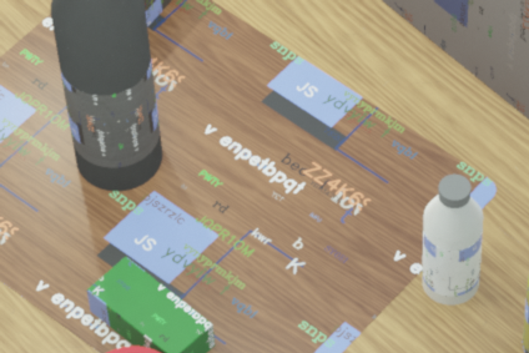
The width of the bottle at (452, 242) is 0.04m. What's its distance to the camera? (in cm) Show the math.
True span = 4.0 cm, as given
Opposite edges: (423, 238), (480, 240)
Apparent span = sqrt((480 - 423)^2 + (240 - 238)^2) = 57 px
Focal length ≈ 2440 px
Distance from the camera = focal length * true span / apparent span = 2440 * 4.0 / 57 = 171.2 cm
